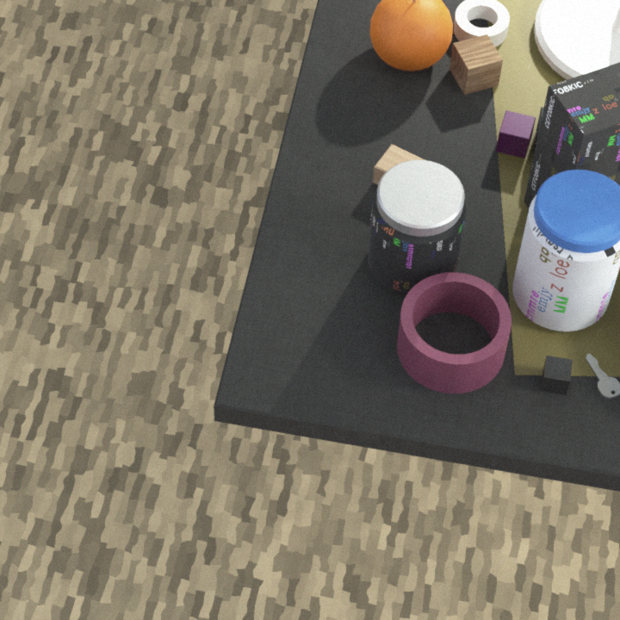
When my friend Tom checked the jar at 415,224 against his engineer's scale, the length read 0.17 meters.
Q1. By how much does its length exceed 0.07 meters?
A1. Going by the figure you gave, it's 0.1 meters.

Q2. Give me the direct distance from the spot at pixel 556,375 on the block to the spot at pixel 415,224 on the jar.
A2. Straight line: 0.25 meters.

